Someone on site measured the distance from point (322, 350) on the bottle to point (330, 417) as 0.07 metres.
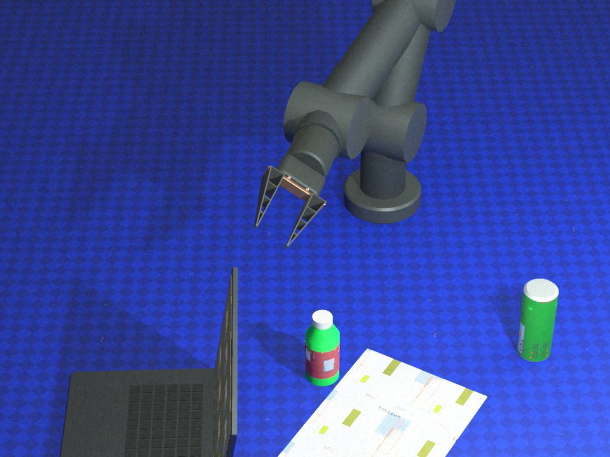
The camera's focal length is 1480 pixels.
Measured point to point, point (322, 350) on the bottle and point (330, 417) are 0.07 metres apart.
